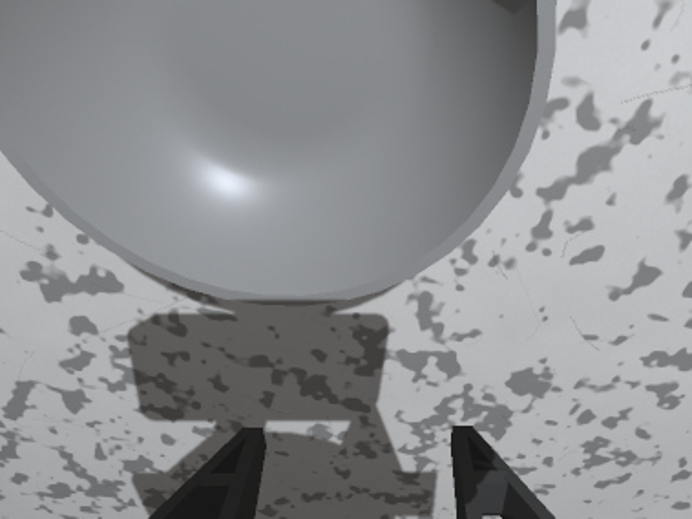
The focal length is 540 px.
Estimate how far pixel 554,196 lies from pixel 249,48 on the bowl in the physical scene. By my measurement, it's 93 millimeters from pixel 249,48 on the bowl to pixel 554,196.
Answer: 93 millimeters.
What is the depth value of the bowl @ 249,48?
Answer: 138 millimeters.
